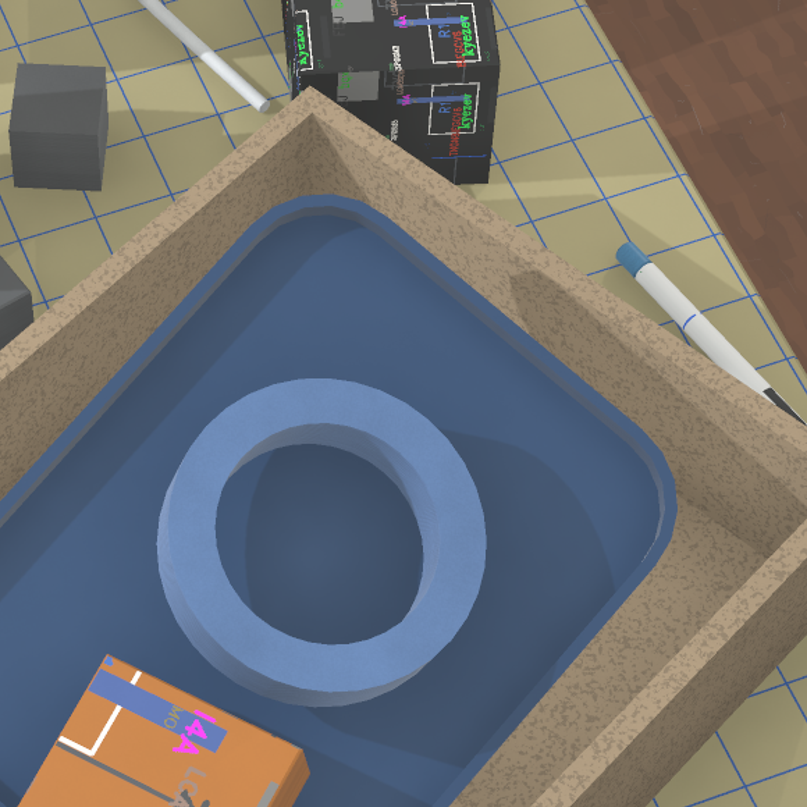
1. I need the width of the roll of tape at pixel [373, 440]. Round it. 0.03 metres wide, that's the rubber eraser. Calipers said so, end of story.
About 0.11 metres.
